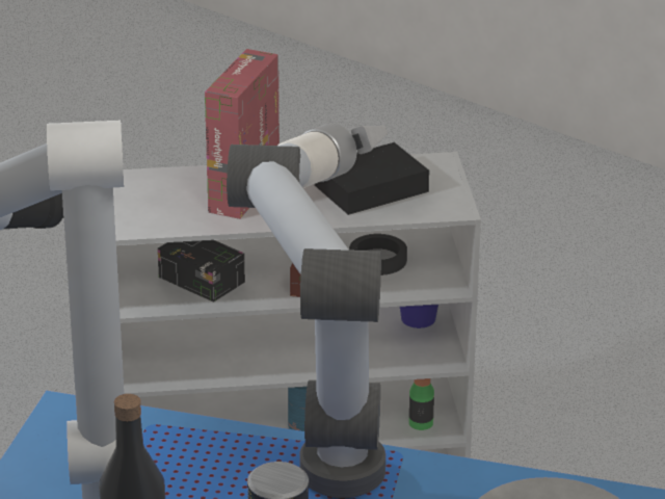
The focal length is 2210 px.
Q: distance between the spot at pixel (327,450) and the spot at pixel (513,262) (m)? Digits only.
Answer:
2.31
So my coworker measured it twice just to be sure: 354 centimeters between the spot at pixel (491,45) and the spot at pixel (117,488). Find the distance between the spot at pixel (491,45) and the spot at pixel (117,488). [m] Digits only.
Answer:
3.54
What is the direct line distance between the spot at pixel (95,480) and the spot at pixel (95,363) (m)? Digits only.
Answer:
0.17
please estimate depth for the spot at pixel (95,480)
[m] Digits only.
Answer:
2.83
